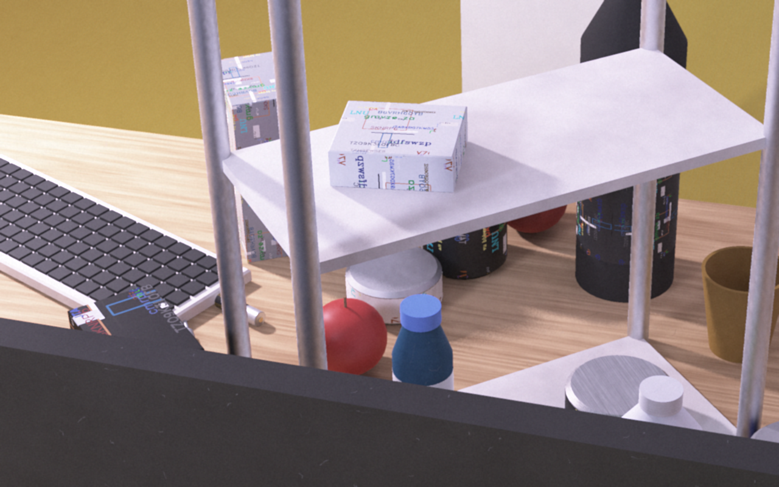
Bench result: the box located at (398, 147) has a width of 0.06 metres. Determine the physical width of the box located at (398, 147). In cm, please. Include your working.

Real size = 6.0 cm, as given
There's nothing to calculate: the width is 6.0 cm.
